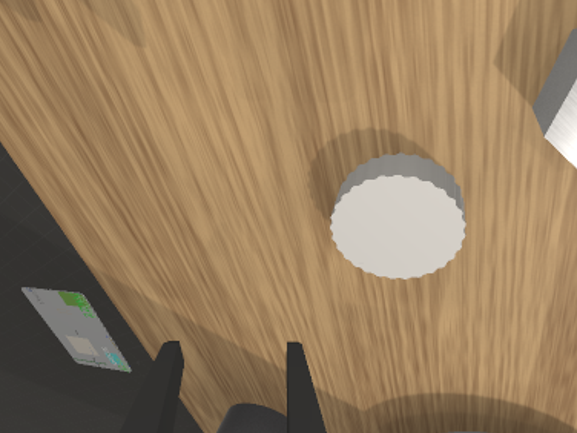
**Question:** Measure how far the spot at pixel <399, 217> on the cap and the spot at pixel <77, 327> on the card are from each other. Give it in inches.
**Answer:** approx. 9.9 in

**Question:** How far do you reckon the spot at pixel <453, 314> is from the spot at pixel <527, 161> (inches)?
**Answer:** approx. 3.1 in

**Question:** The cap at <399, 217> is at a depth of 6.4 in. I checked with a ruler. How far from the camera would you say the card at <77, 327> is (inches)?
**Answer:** approx. 12.4 in

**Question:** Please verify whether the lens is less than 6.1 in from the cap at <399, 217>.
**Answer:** no

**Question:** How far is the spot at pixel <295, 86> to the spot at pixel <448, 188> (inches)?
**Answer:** approx. 2.7 in

